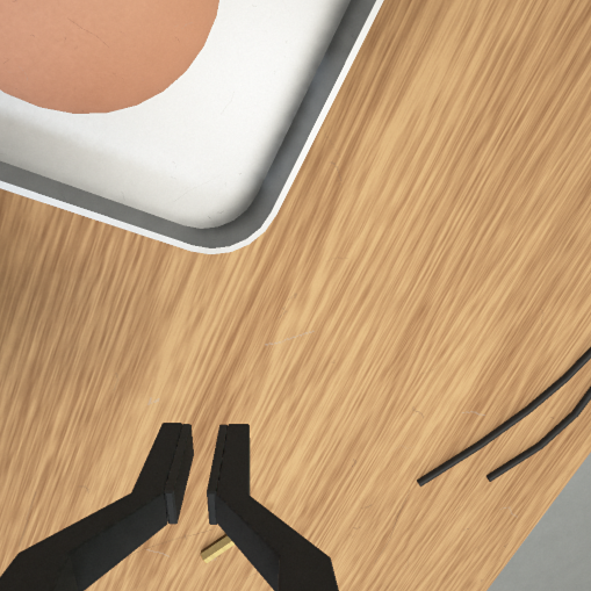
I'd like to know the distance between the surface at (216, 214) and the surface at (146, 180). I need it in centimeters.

2.7 centimeters

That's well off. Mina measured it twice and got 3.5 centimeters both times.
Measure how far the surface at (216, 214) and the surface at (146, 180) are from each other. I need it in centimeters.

3.5 centimeters

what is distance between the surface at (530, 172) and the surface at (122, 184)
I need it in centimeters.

22 centimeters

